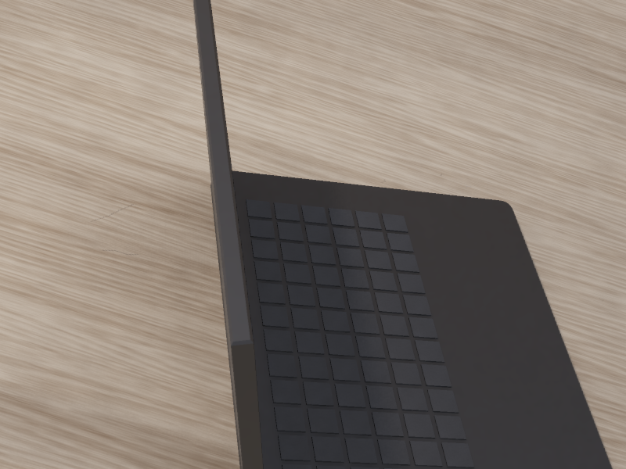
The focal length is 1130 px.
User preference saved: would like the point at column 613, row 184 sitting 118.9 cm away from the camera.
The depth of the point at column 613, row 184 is 89.3 cm.
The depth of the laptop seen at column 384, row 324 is 69.3 cm.
